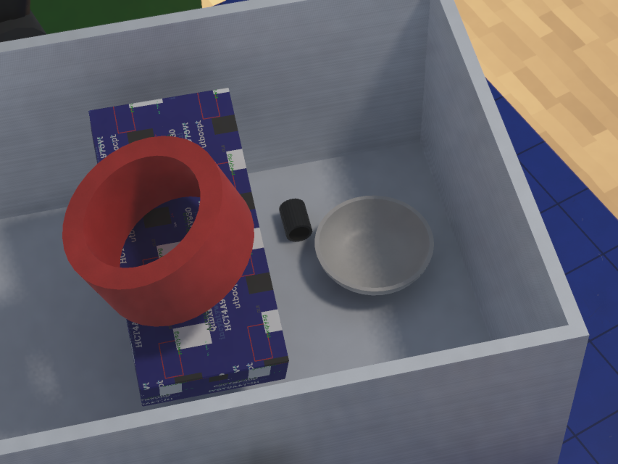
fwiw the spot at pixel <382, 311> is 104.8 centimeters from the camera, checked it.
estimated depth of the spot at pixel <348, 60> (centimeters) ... 105.1
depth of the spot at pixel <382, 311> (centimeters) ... 104.8
